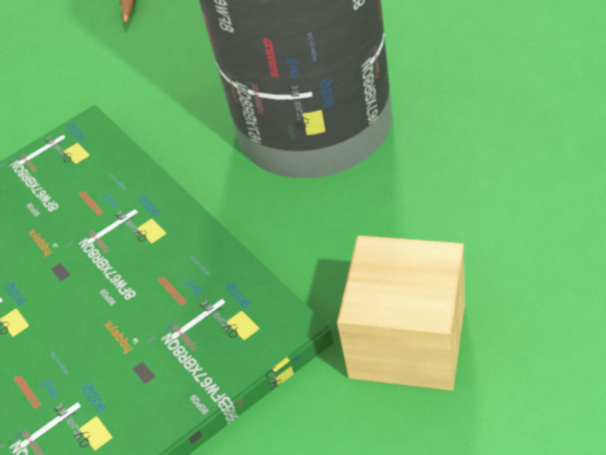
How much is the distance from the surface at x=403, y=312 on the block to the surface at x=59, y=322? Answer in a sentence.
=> As the crow flies, the surface at x=403, y=312 on the block to the surface at x=59, y=322 is 12.2 cm.
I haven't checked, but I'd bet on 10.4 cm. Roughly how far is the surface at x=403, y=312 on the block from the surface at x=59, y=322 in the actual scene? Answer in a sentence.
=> In the real scene, the surface at x=403, y=312 on the block and the surface at x=59, y=322 are separated by 12.2 cm, point to point.
